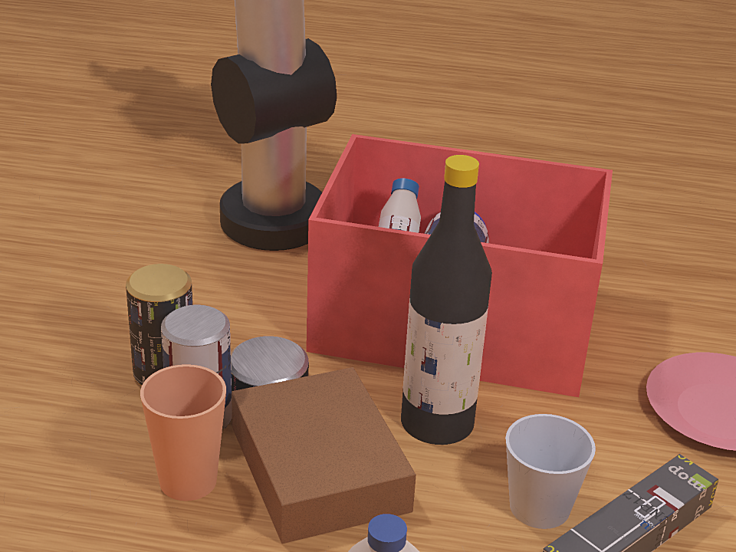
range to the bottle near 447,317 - 114 cm
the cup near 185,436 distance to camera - 109 cm
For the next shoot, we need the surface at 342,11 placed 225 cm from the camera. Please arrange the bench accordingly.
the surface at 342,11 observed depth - 219 cm
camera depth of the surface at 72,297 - 142 cm
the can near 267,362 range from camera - 127 cm
